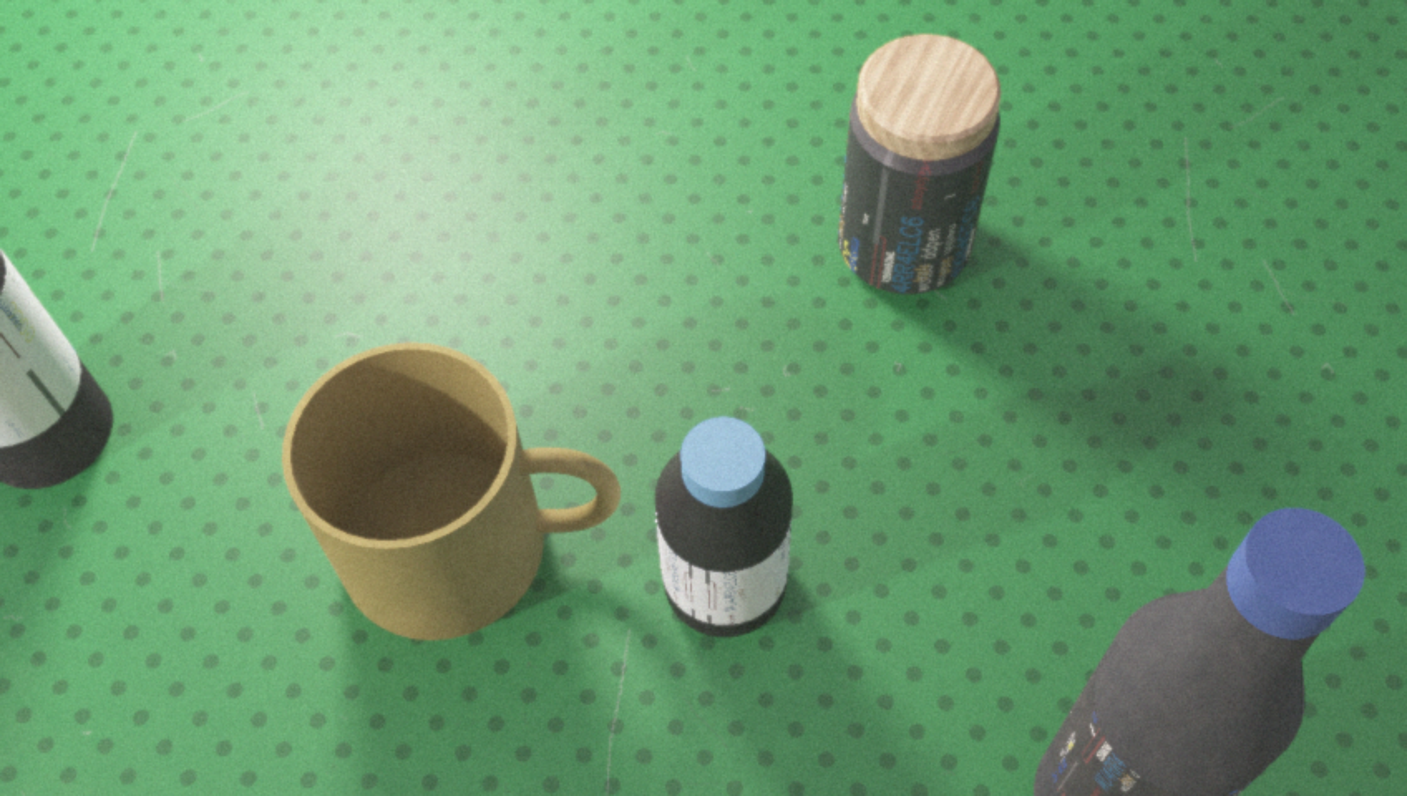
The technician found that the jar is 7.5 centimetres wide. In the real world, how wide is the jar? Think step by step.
Real span = 7.5 cm (from the question)
There's nothing to calculate: the width is 7.5 cm.
